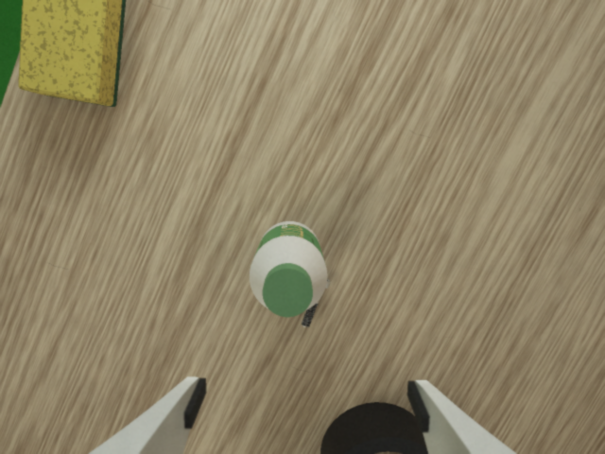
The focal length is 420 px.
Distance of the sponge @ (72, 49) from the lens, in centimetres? The sponge @ (72, 49) sits about 29.2 cm away.
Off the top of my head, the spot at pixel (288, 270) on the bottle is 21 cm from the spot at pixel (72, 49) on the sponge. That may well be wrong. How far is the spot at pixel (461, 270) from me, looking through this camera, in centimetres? 36 cm or so.
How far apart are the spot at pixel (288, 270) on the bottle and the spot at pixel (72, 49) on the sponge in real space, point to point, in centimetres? Around 21.9 cm.
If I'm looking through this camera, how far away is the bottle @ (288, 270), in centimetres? I'd say 24.4 cm.
